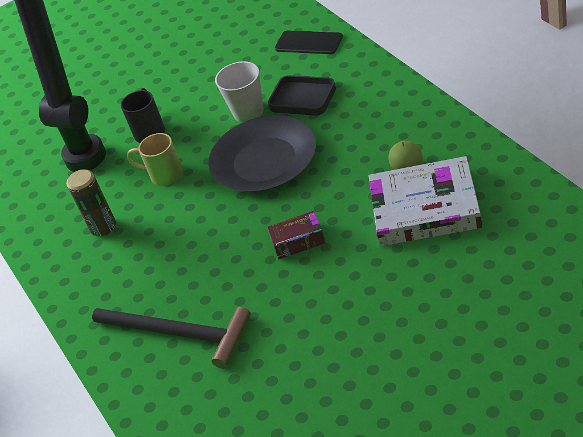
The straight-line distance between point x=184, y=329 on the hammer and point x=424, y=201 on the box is 0.47 meters.
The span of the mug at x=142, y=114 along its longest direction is 0.1 meters.
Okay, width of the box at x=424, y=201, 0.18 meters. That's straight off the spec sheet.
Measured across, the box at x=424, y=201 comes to 0.18 meters.
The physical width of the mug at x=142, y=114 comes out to 0.07 meters.
